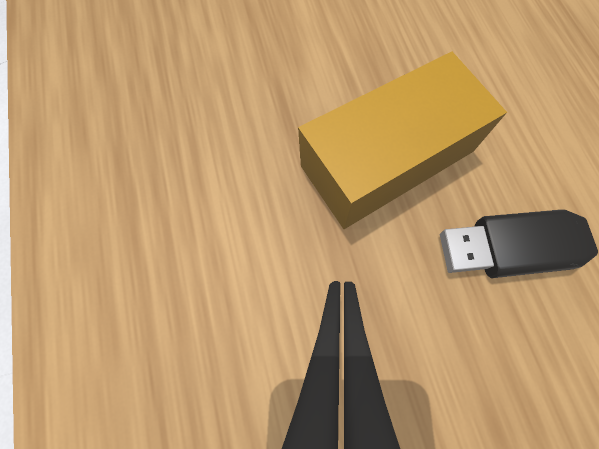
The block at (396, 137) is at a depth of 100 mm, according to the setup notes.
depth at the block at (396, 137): 100 mm
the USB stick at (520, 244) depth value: 102 mm
